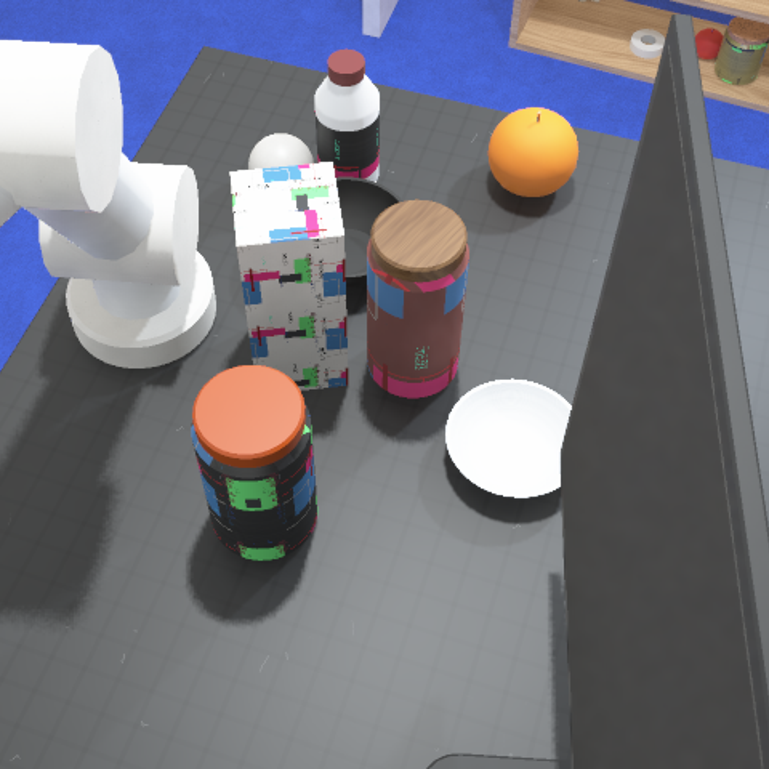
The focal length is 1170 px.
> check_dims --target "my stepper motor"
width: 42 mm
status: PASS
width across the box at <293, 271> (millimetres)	70
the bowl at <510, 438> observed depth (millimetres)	876
